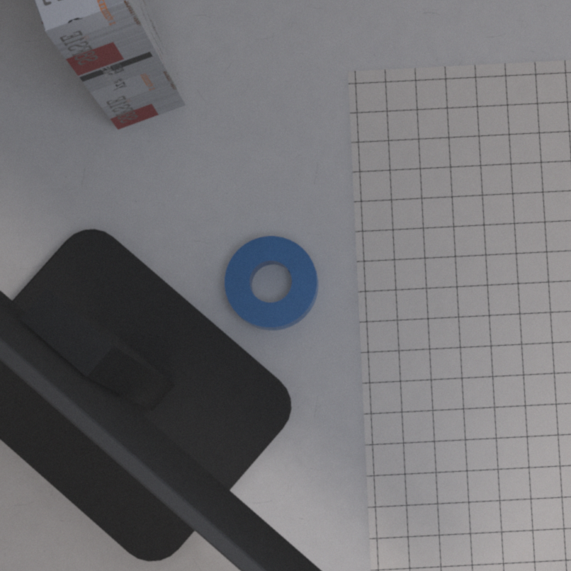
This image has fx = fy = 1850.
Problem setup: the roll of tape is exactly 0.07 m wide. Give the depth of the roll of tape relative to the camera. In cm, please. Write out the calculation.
Physical span = 7.0 cm (as stated)
Endpoints: (224, 283), (317, 283)
Apparent span = 317 - 224 = 93 px
Distance = focal length * physical span / apparent span = 1850 * 7.0 / 93 = 139.2 cm
